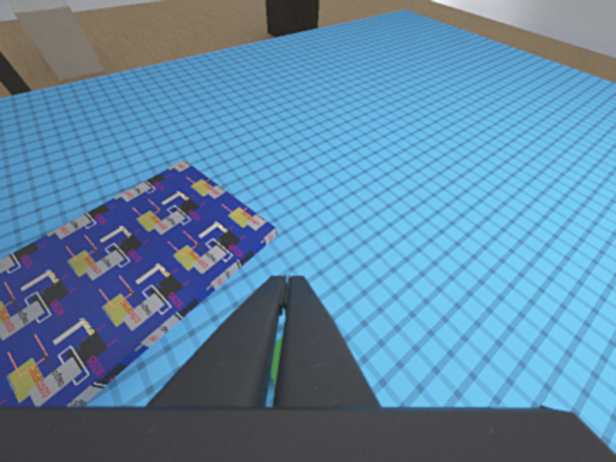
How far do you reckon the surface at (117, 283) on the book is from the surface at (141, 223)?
The straight-line distance between the surface at (117, 283) on the book and the surface at (141, 223) is 2.7 in.
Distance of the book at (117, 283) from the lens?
The camera is separated from the book at (117, 283) by 9.3 in.
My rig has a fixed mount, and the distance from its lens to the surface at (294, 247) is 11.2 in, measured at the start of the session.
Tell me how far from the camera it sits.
The camera sees the surface at (294, 247) at a depth of 11.2 in.
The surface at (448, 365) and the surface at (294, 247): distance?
A straight line from the surface at (448, 365) to the surface at (294, 247) would be 7 in long.
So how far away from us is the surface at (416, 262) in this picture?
The distance between the lens and the surface at (416, 262) is 11 in.
